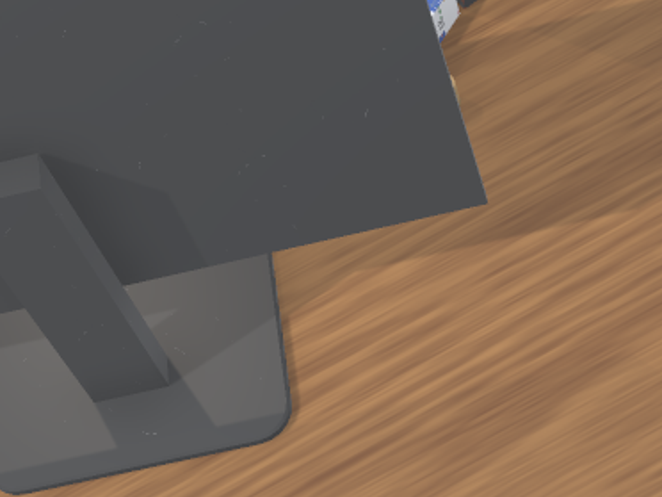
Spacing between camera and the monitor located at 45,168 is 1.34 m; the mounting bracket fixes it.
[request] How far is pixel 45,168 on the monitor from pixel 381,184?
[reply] It comes to 0.22 m.
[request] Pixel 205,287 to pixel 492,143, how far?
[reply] I get 0.24 m.
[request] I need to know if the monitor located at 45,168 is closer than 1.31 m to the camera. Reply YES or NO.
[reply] NO
